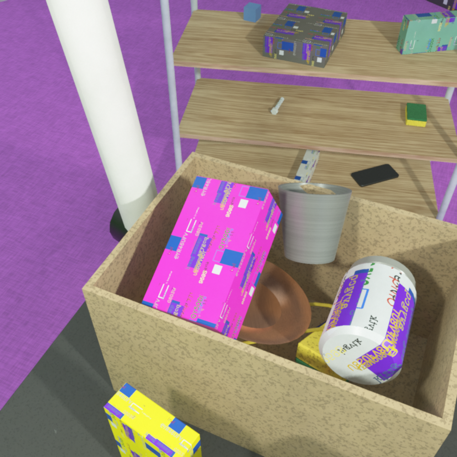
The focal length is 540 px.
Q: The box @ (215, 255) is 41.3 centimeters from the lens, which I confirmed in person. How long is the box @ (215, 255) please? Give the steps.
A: Depth ≈ 41.3 cm, as given
Endpoints: (188, 322), (241, 184)
Apparent size = sqrt((241 - 188)^2 + (322 - 184)^2) = 148 px
True size = depth * apparent size / focal length = 41.3 * 148 / 540 = 11.3 cm
